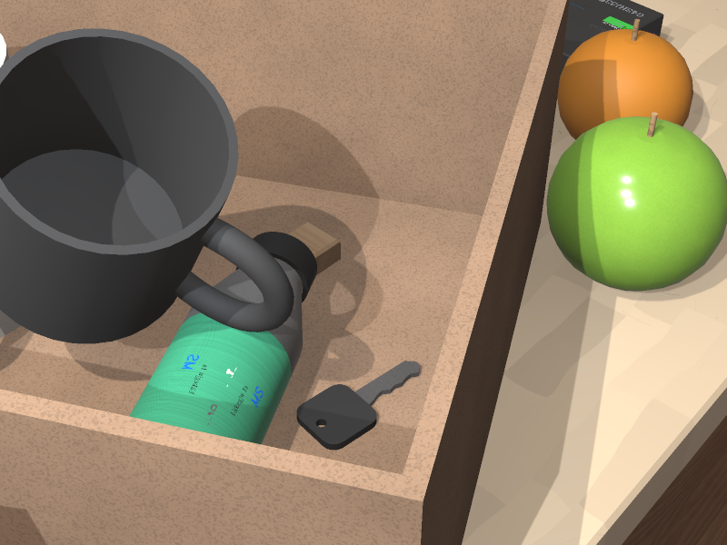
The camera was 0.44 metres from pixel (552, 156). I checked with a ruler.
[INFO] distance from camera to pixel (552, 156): 0.44 metres
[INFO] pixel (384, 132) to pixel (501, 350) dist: 0.108 metres
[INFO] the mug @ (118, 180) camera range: 0.331 metres
